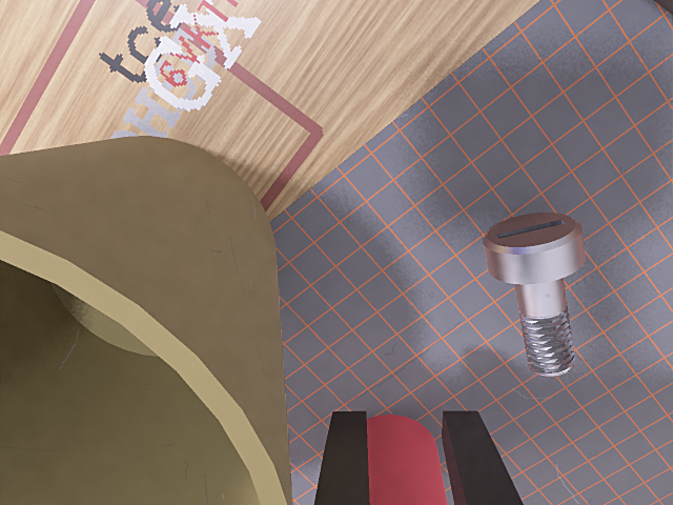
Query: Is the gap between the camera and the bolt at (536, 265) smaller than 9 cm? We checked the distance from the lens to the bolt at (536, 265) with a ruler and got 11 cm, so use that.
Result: no
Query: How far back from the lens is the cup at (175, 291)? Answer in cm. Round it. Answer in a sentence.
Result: The z-distance from the camera to the cup at (175, 291) is 6 cm.
